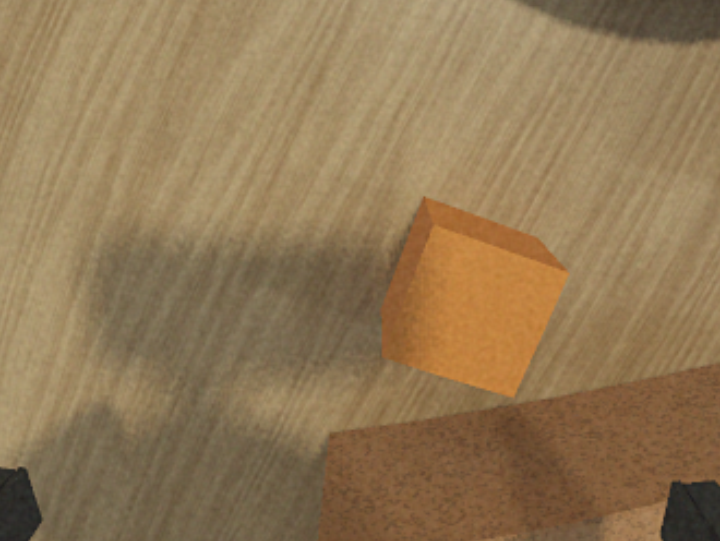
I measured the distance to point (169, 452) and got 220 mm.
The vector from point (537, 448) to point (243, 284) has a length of 97 mm.
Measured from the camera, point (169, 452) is 220 mm away.
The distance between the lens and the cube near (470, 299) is 164 mm.
